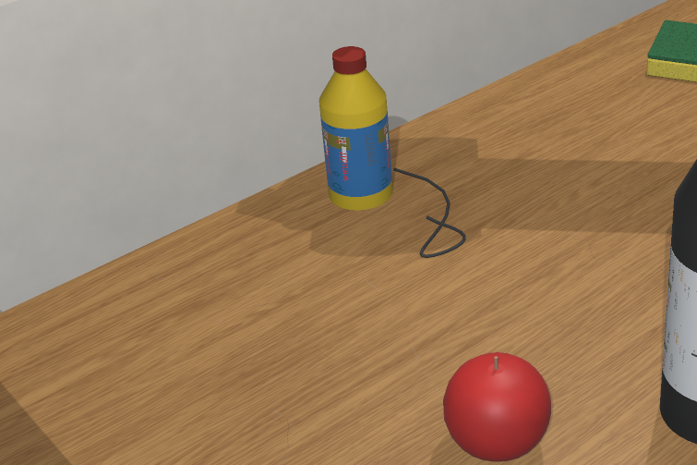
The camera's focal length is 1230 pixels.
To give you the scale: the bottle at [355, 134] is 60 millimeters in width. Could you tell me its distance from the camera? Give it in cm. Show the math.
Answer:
Physical size = 6.0 cm (from the question)
Edge pixels: (322, 130), (387, 125)
Size in the image = √((387 - 322)² + (130 - 125)²) = 65 px
Distance = focal length · physical size / size in the image = 1230 · 6.0 / 65 = 113.5 cm
